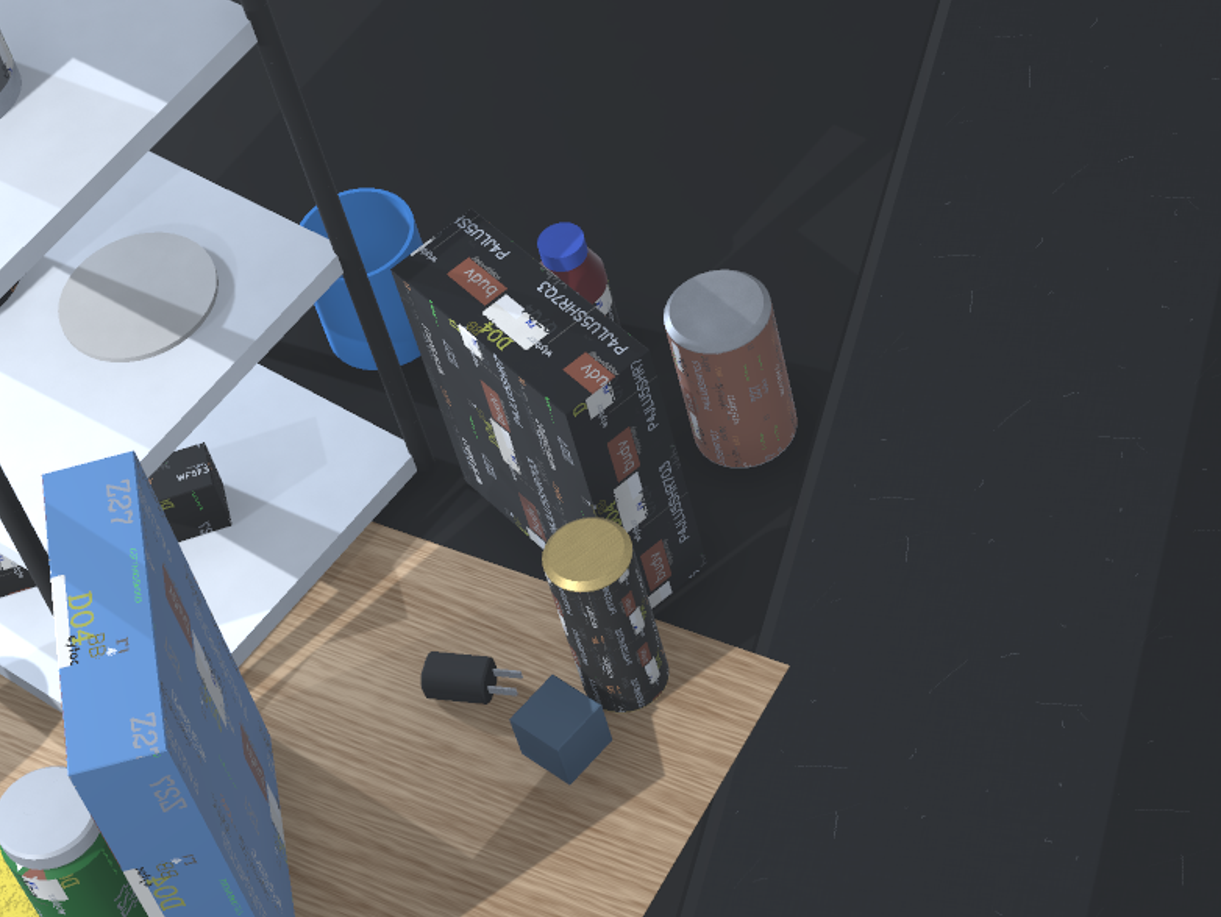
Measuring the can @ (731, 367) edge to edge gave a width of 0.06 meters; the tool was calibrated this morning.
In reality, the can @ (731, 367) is 0.06 meters wide.
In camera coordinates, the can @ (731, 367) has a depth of 1.87 meters.
